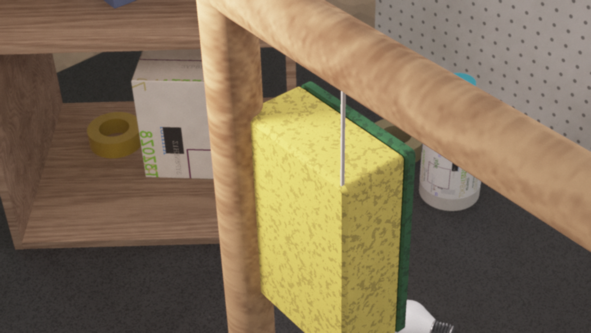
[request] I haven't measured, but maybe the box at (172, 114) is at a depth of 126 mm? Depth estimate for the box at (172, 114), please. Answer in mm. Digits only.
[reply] 955
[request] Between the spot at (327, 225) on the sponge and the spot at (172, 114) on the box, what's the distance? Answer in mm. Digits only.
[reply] 553
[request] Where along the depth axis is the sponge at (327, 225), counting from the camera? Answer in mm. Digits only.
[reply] 423
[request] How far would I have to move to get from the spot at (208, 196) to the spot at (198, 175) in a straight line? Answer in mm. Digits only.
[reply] 31
